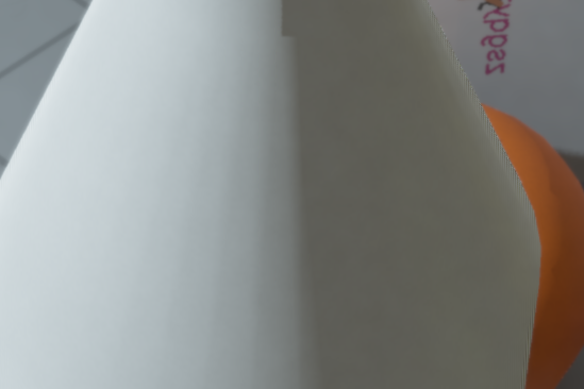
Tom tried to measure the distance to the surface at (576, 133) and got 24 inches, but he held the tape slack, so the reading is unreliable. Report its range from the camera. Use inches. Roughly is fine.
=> 21 inches.
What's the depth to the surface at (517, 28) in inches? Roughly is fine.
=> 20 inches.
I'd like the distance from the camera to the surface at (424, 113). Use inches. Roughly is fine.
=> 11 inches.
